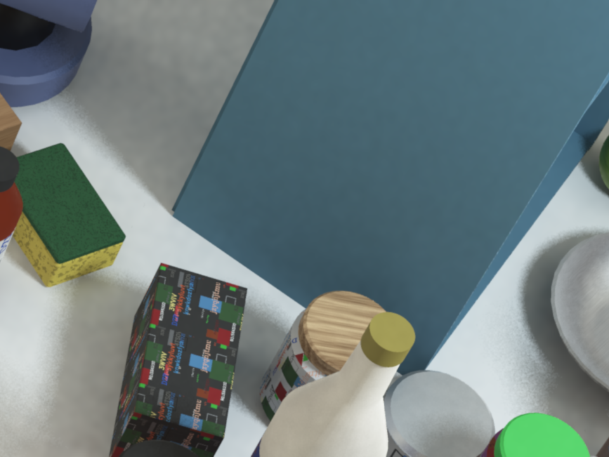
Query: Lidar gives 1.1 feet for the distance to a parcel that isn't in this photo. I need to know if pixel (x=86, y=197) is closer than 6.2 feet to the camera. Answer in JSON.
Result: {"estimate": false}
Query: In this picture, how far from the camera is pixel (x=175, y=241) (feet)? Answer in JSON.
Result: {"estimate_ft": 8.3}
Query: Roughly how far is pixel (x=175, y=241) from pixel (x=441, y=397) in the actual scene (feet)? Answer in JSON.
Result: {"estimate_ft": 0.7}
